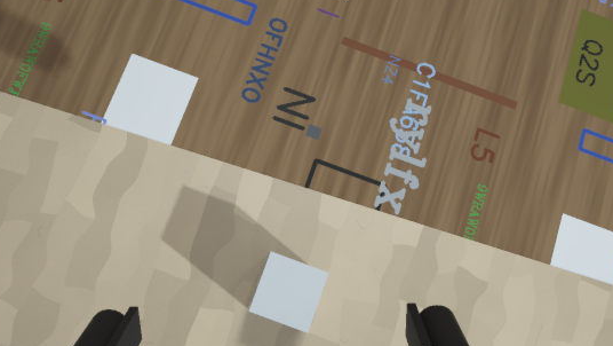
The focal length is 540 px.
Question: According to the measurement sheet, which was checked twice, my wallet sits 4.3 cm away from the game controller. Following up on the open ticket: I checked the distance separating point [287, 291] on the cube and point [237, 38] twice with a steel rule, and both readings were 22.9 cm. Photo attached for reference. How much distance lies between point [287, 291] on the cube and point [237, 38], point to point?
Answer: 22.9 cm

